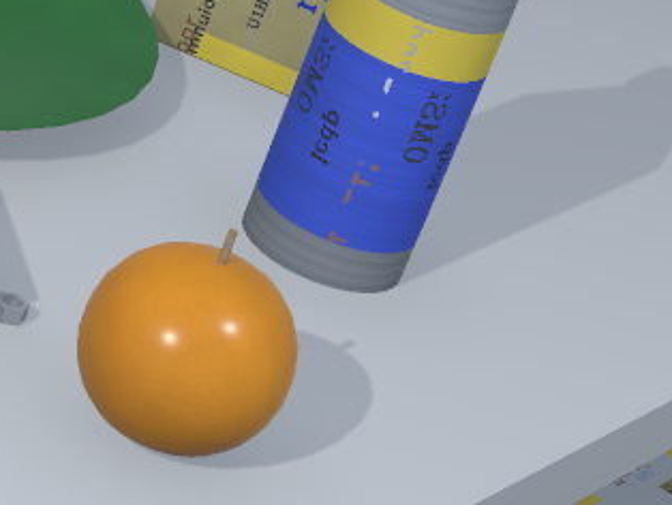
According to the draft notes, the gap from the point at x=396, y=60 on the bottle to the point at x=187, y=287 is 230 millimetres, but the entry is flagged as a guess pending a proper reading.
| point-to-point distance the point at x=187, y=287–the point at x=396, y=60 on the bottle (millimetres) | 152 |
